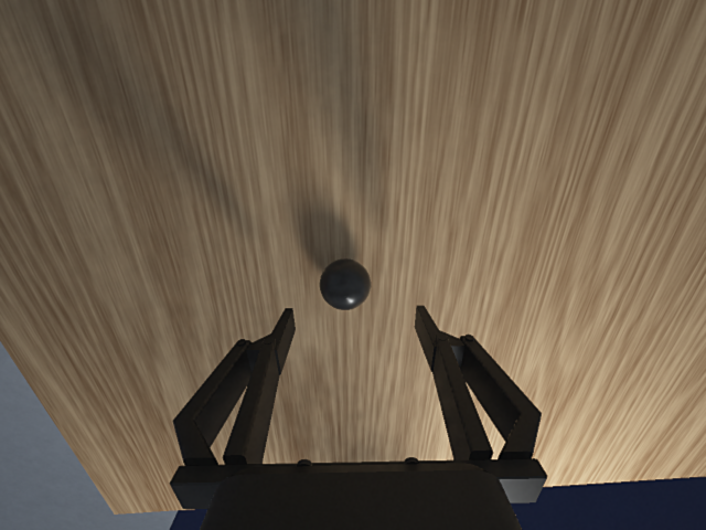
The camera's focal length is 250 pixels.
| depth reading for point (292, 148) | 7 in |
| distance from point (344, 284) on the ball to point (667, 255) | 11.4 in |
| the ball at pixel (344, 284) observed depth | 7 in |
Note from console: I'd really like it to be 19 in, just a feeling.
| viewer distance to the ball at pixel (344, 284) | 7 in |
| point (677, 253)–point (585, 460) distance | 11.5 in |
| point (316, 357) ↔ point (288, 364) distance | 1.1 in |
